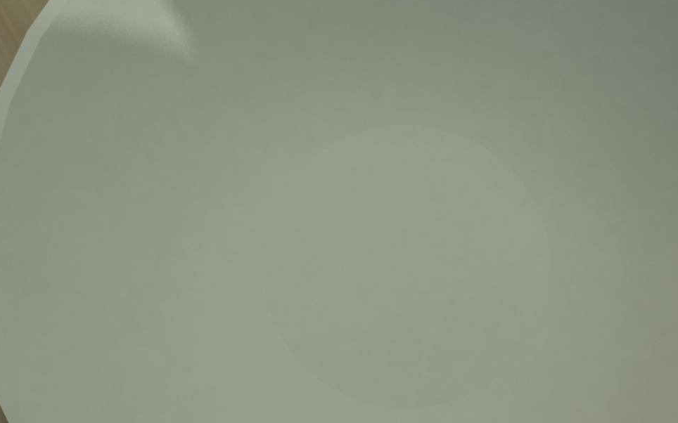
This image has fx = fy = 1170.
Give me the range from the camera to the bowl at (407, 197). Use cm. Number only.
26.9

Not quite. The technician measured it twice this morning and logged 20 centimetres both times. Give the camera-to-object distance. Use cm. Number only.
20

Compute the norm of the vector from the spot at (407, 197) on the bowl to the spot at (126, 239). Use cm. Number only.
4.8

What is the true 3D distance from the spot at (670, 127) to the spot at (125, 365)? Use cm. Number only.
9.4

